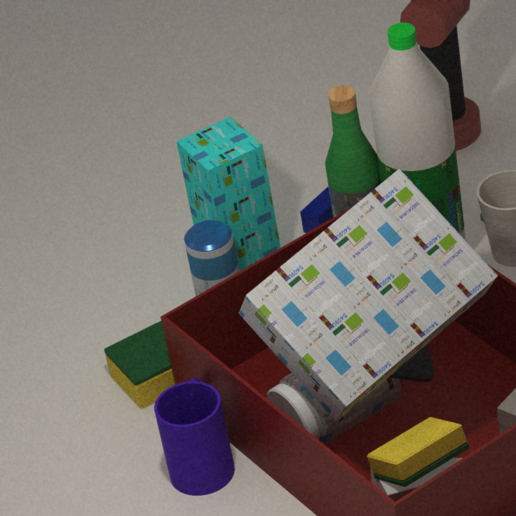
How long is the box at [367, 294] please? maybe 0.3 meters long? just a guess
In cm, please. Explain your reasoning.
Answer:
Depth ≈ 248.4 cm
Endpoints: (285, 364), (449, 222)
Apparent size = √((449 − 285)² + (364 − 222)²) = 217 px
Focal length ≈ 2430 px
Real size = depth × apparent size / focal length = 248.4 × 217 / 2430 = 22.2 cm
